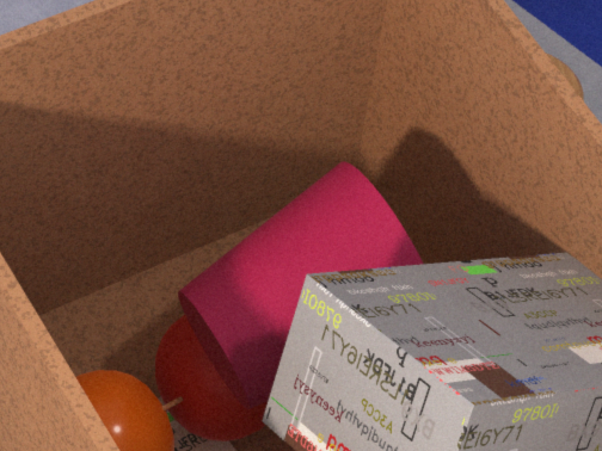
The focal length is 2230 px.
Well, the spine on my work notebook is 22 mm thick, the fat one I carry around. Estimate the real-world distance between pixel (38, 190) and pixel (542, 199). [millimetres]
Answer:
about 231 mm
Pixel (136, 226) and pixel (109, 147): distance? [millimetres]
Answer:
about 76 mm
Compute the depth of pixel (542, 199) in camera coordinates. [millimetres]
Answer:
about 999 mm
